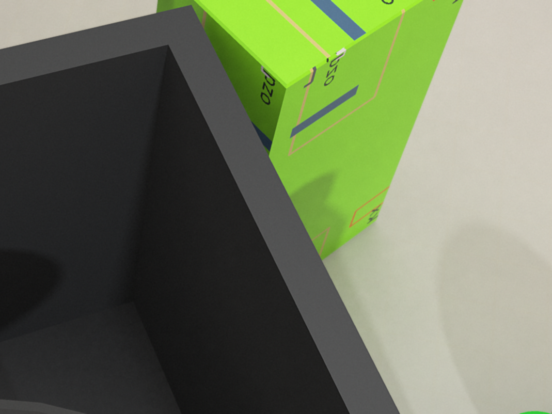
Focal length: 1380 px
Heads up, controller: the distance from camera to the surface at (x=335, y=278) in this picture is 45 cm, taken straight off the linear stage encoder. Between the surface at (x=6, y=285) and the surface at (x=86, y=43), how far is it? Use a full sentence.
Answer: Between the surface at (x=86, y=43) and the surface at (x=6, y=285), the distance is 9 cm.
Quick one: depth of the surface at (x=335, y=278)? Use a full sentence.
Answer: In camera coordinates, the surface at (x=335, y=278) has a depth of 45 cm.
